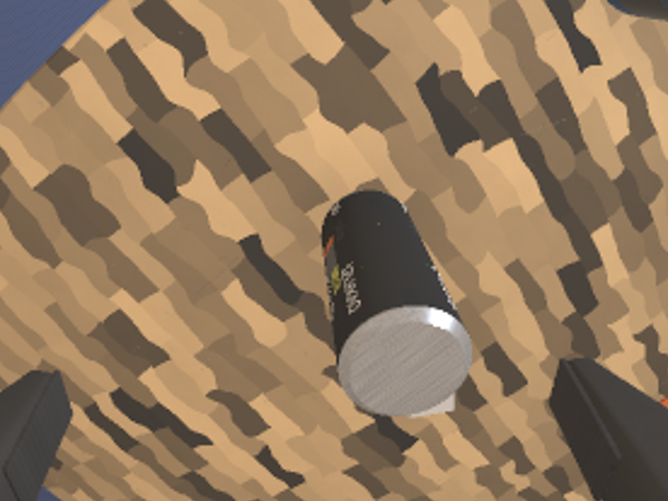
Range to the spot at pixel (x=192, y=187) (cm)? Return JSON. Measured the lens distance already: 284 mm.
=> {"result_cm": 28.4}
